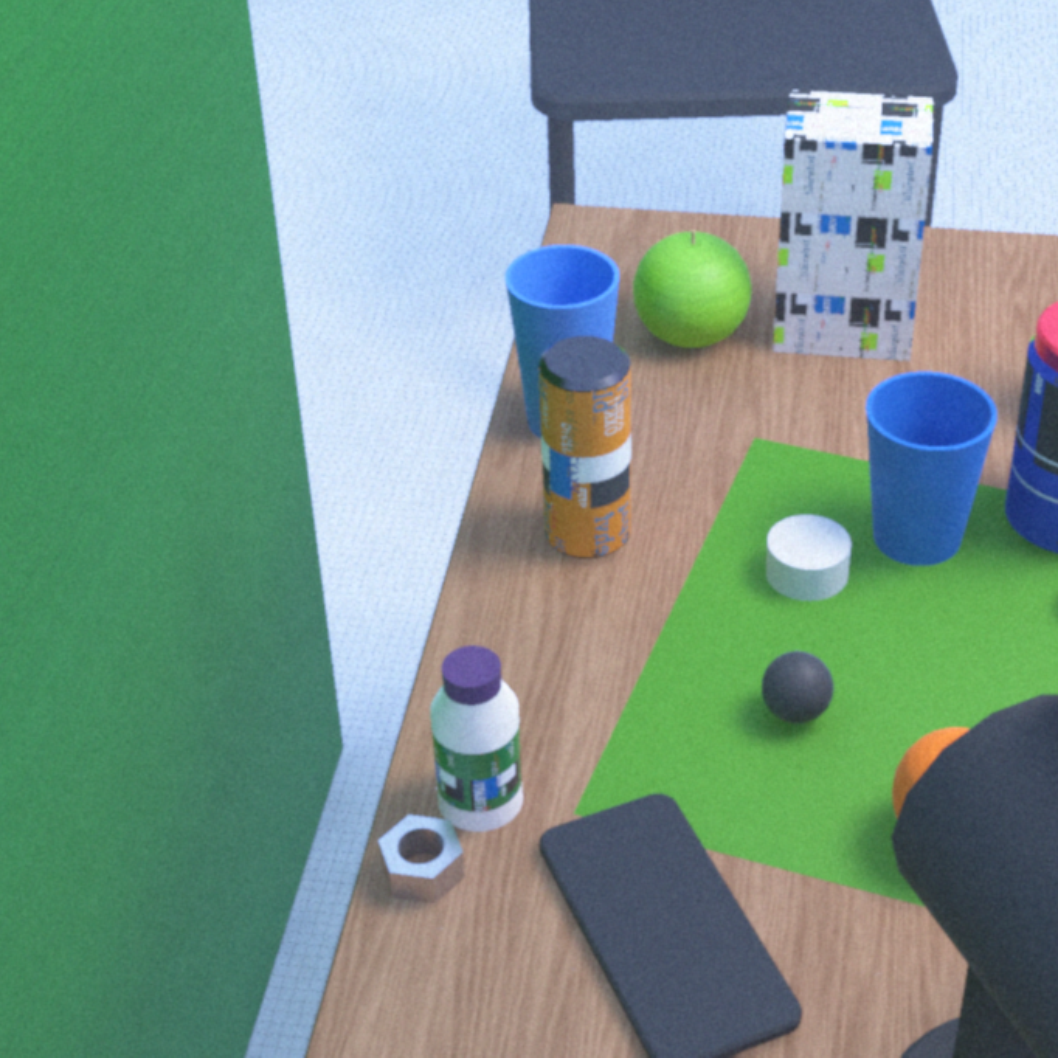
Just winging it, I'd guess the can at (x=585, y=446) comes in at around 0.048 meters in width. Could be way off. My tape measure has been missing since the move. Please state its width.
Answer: About 0.052 meters
